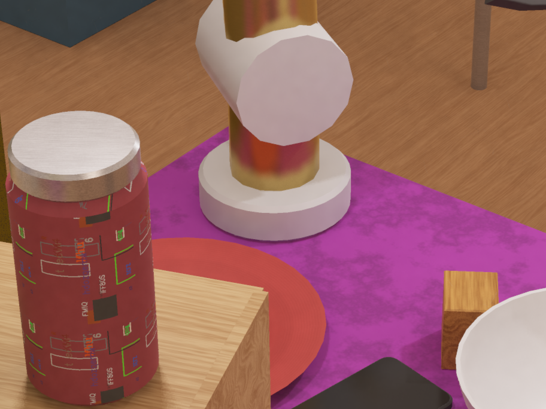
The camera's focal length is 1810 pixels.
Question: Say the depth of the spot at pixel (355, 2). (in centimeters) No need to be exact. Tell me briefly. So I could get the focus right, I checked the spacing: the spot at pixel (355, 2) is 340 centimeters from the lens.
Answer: In camera coordinates, the spot at pixel (355, 2) has a depth of 340 centimeters.

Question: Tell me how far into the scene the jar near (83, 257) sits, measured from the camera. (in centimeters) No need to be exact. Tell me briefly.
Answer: The jar near (83, 257) sits 83 centimeters from the camera.

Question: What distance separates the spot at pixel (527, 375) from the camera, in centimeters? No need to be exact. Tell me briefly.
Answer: The depth of the spot at pixel (527, 375) is 132 centimeters.

